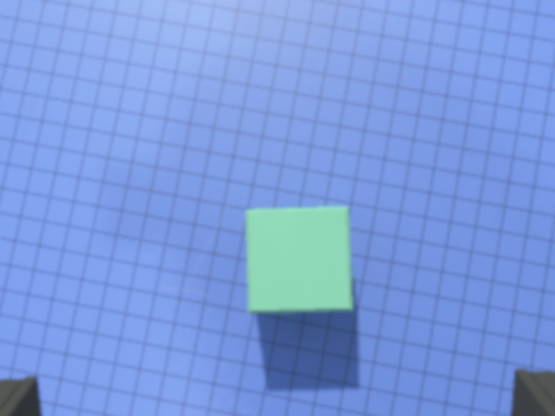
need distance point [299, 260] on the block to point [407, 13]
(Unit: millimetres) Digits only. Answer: 106
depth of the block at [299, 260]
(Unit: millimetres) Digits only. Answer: 199
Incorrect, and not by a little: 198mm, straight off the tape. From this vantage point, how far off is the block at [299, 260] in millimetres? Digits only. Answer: 198
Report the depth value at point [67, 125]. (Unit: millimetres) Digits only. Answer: 238
